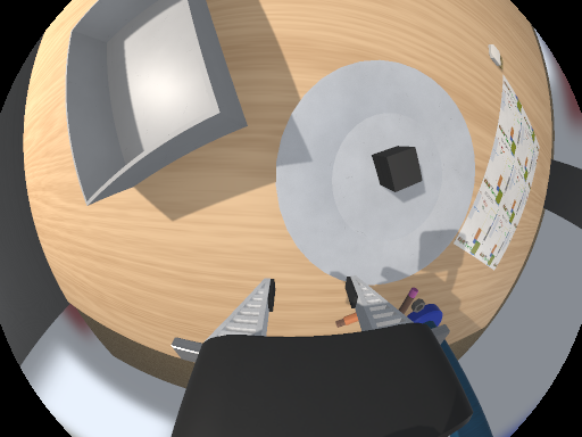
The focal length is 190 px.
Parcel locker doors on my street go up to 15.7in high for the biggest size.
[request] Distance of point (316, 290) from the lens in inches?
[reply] About 8.3in
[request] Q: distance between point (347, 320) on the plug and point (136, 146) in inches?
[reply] About 12.7in
